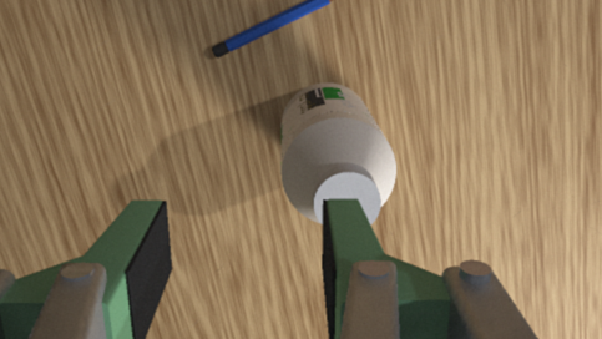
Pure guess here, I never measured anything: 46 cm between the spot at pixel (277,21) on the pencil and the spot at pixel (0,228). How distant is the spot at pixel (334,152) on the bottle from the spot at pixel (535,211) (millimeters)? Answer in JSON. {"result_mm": 202}
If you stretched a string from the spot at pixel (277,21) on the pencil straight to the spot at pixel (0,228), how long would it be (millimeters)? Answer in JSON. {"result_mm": 238}
